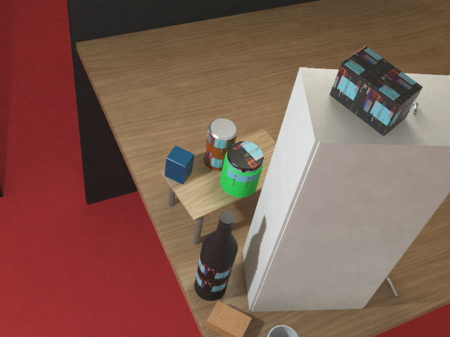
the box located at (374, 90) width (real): 13 cm
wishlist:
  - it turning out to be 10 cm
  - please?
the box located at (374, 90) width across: 13 cm
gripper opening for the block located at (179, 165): 7 cm
